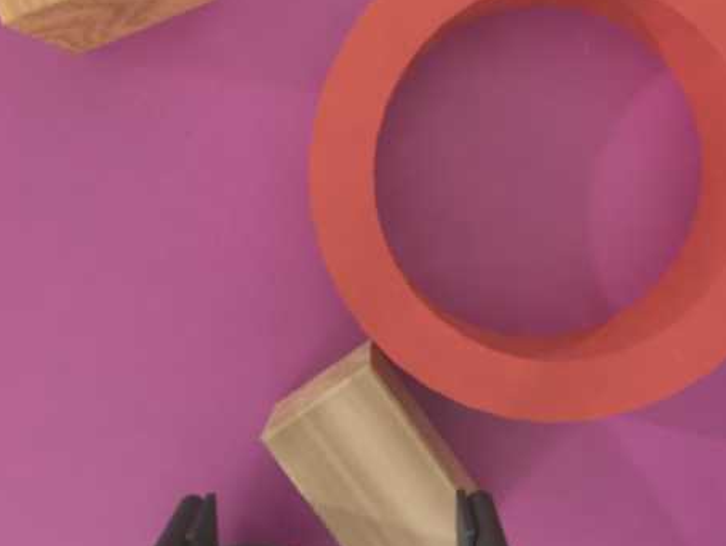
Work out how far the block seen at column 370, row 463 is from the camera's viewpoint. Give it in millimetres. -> 155
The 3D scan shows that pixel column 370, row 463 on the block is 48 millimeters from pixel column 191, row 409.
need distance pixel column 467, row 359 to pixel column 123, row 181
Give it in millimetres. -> 85
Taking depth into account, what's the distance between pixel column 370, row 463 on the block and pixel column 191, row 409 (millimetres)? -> 48
